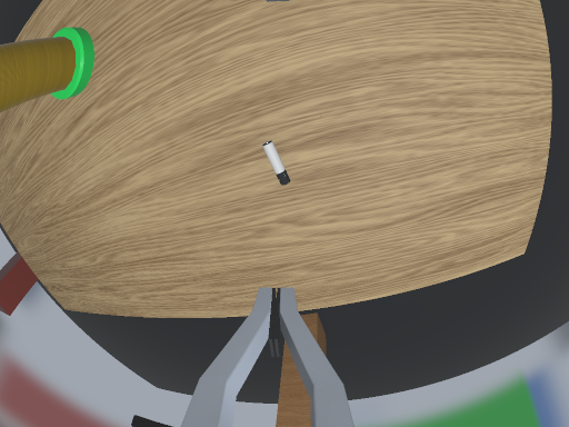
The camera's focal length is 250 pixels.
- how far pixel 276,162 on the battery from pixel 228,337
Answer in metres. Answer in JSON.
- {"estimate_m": 2.362}
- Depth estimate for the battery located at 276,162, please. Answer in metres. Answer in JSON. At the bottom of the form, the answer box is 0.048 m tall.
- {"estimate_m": 0.227}
